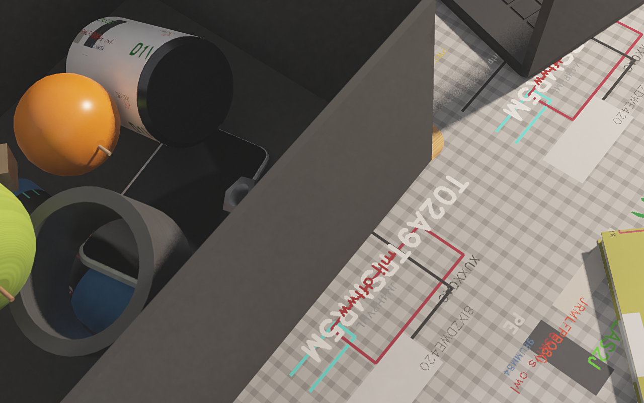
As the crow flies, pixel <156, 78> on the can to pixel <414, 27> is 173mm.
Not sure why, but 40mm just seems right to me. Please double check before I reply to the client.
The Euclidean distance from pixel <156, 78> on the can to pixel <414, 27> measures 173mm.
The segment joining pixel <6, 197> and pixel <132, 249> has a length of 106mm.
